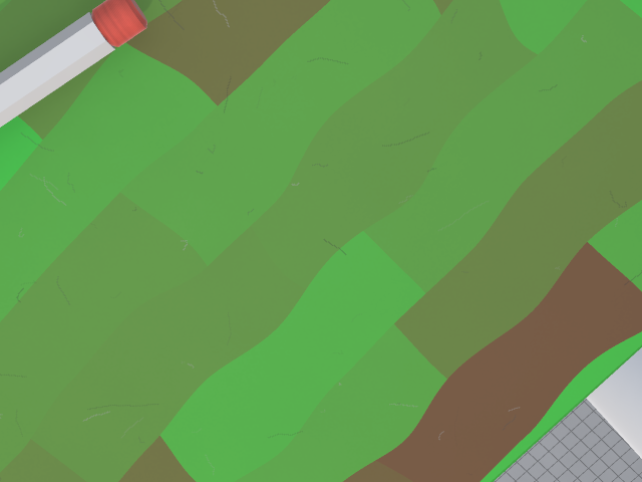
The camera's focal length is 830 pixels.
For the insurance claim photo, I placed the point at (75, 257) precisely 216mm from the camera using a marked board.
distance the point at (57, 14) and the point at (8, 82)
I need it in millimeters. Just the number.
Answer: 21
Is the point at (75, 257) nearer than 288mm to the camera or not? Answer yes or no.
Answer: yes
